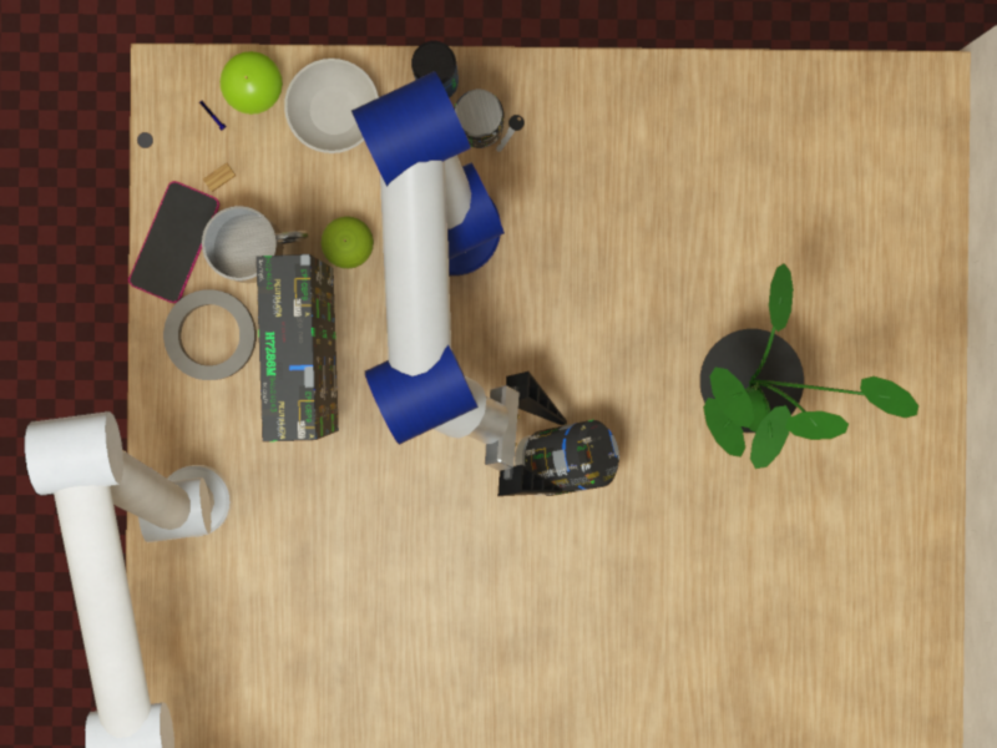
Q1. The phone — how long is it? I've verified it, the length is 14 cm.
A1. 14 cm

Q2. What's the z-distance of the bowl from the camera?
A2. 221 cm

